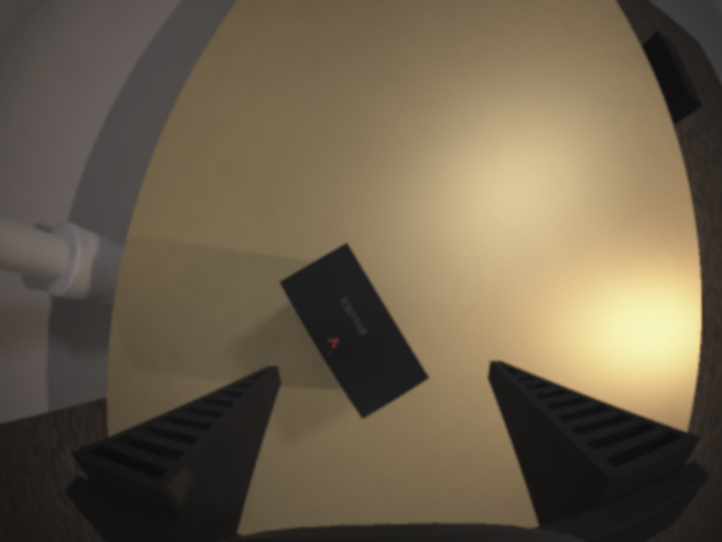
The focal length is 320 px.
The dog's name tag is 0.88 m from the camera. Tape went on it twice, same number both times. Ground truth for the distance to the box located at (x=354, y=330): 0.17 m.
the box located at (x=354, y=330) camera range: 0.17 m
